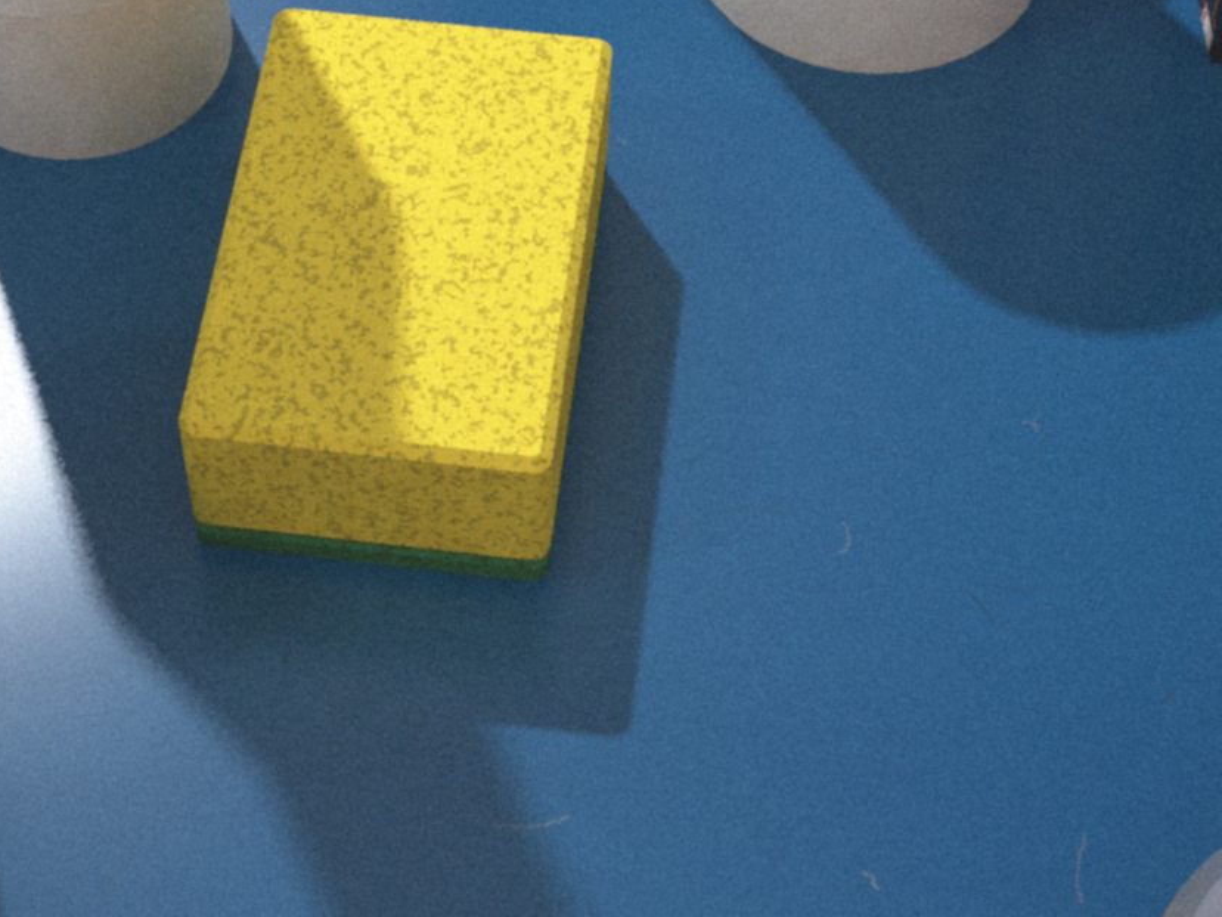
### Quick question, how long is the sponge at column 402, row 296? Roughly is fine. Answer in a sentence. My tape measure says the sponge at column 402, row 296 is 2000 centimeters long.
I think there's been a mix-up: it looks like 10 centimeters, not 2000 centimeters.

